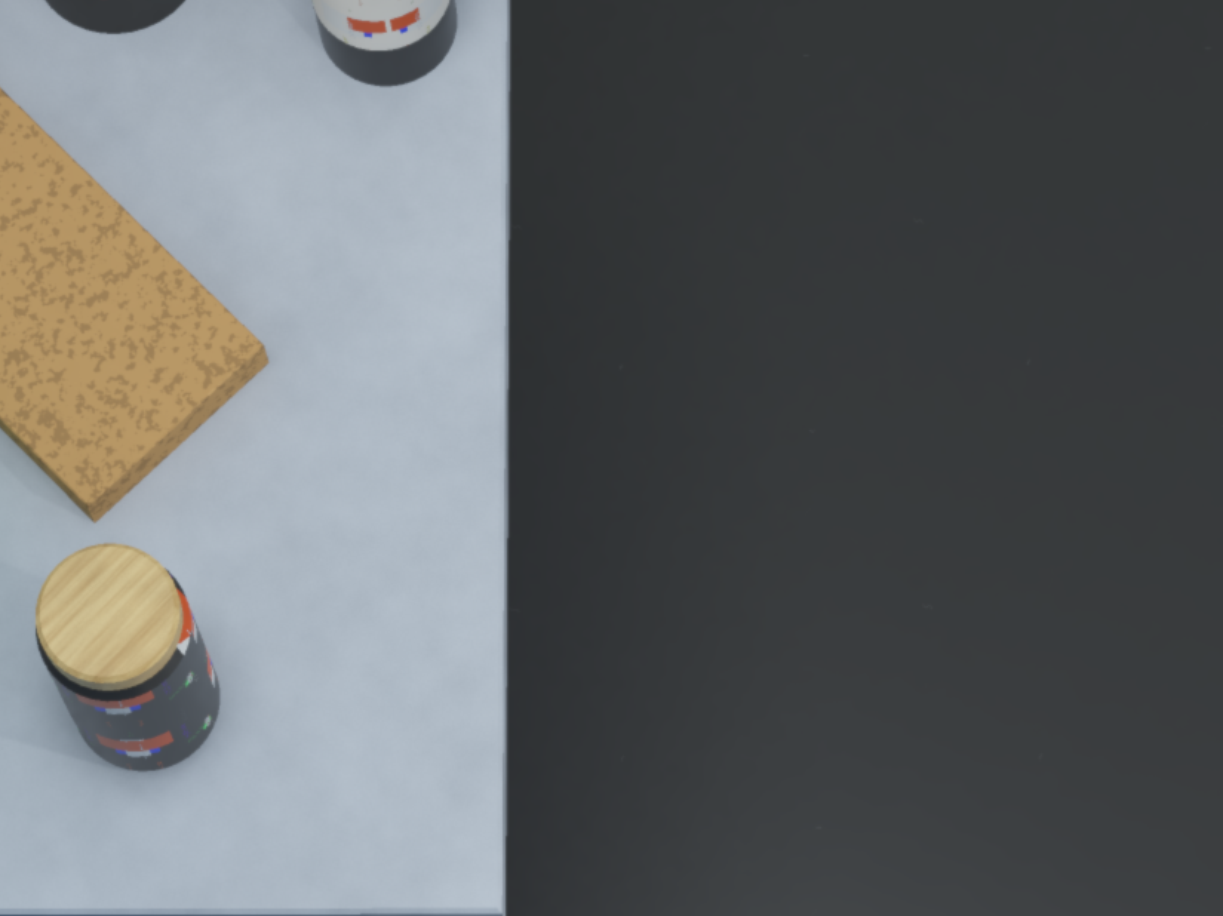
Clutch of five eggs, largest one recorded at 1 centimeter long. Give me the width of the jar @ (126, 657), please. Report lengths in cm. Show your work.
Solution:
Depth ≈ 194.1 cm
Edge pixels: (56, 685), (197, 628)
Apparent span = √((197 − 56)² + (685 − 628)²) = 152 px
Focal length ≈ 4970 px
Real span = depth × apparent span ÷ focal length = 194.1 × 152 ÷ 4970 = 5.9 cm
